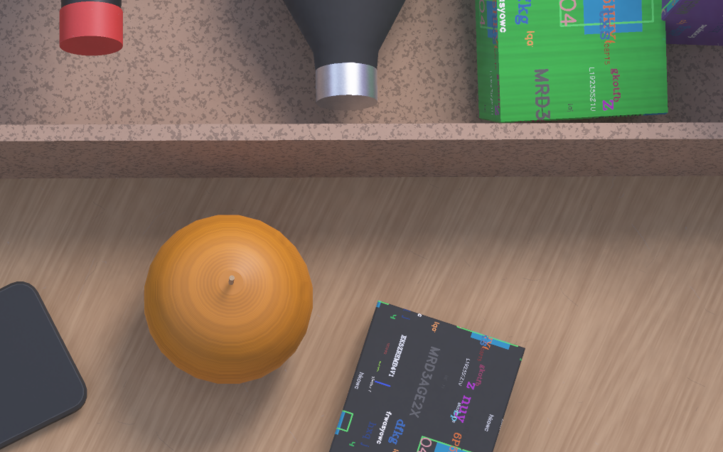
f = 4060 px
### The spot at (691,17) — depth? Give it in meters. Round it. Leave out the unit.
2

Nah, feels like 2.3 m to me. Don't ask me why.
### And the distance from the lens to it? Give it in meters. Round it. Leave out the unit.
2

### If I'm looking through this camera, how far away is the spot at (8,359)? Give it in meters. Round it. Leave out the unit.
2

